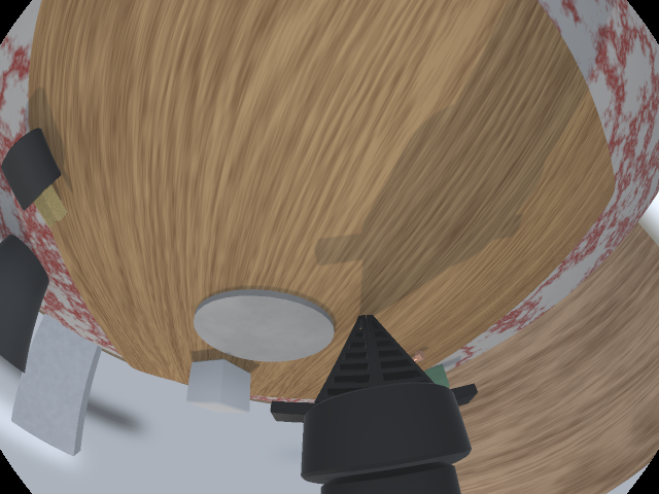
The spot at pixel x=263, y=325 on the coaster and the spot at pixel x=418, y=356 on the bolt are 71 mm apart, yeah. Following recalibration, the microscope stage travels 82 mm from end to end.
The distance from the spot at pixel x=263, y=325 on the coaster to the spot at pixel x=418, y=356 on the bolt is 71 mm.
